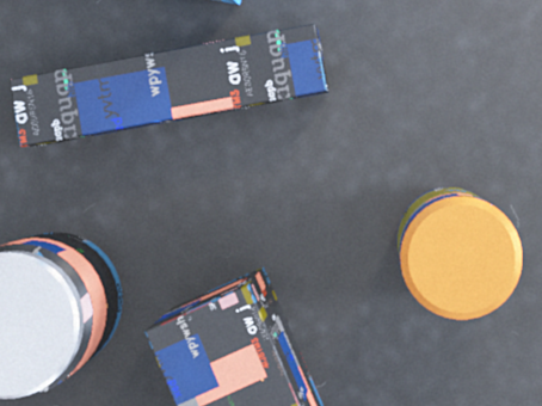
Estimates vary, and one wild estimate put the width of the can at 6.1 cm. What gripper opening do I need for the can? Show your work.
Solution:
Depth ~ 64.7 cm
Endpoints: (399, 253), (521, 253)
Apparent size = 521 - 399 = 122 px
Focal length ~ 1200 px
True size = depth * apparent size / focal length = 64.7 * 122 / 1200 = 6.6 cm
